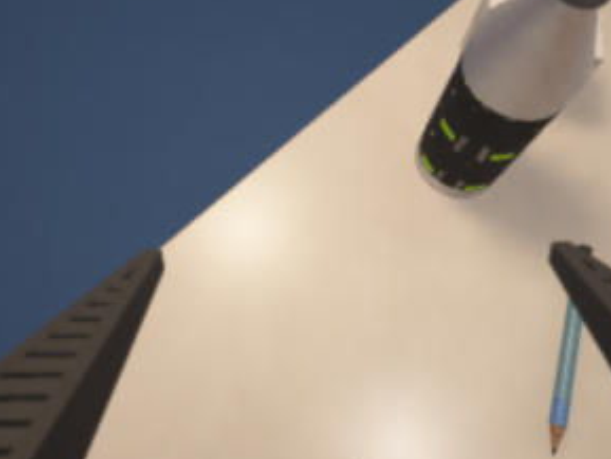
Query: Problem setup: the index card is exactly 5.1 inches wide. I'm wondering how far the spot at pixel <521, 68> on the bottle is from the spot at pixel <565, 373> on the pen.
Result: 7.8 inches
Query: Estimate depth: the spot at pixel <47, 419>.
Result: 3.3 inches
